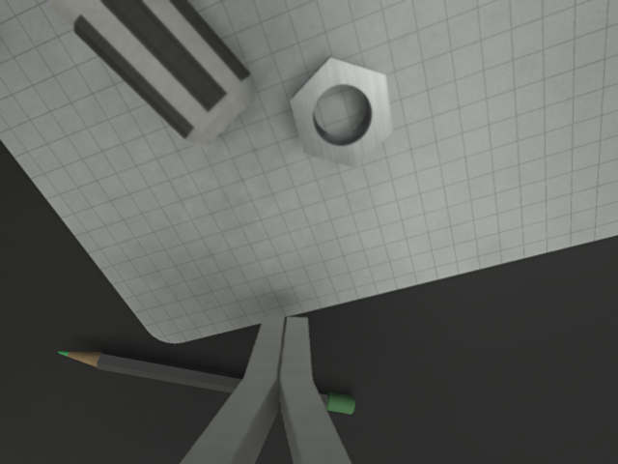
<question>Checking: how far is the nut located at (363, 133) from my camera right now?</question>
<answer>96 mm</answer>
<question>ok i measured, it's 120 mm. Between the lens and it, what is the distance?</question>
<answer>120 mm</answer>
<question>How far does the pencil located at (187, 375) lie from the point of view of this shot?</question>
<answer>198 mm</answer>
